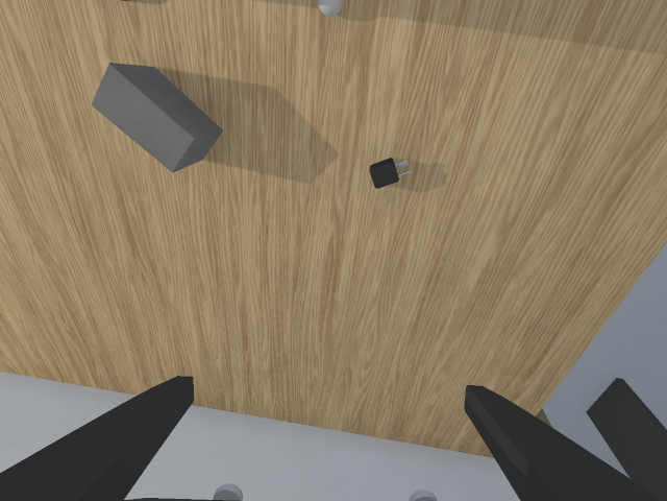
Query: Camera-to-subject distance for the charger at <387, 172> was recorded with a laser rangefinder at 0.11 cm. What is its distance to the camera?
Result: It looks closer to 34.3 cm, so I'd double-check that 0.11 cm.
